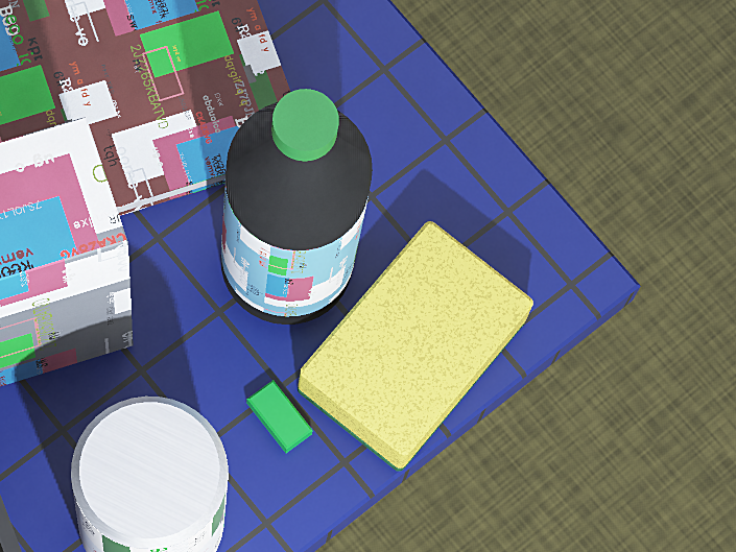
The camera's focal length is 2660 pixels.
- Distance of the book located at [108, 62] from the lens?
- 1.407 metres, roughly.
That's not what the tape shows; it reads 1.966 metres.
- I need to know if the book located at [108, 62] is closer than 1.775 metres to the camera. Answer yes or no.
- No.
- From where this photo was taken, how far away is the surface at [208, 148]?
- It's 1.951 metres away.
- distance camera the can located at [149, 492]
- That's 1.733 metres.
